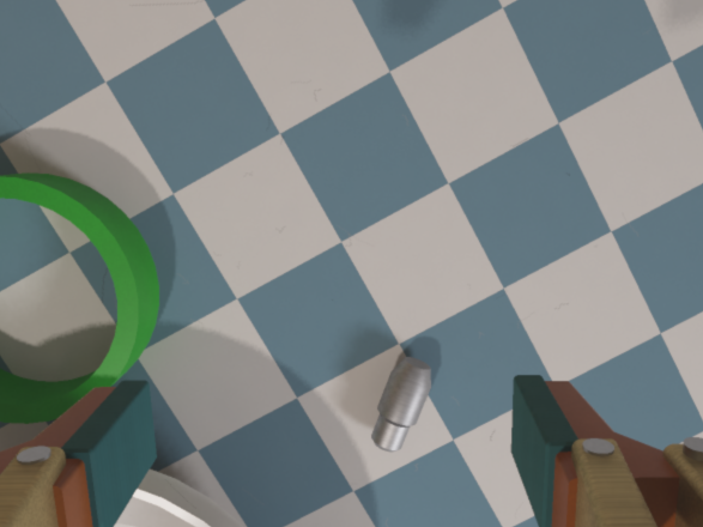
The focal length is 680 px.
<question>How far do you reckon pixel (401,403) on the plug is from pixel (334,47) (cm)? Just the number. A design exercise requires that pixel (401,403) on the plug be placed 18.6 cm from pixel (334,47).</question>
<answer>13.6</answer>
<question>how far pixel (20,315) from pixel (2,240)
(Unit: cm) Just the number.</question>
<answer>3</answer>
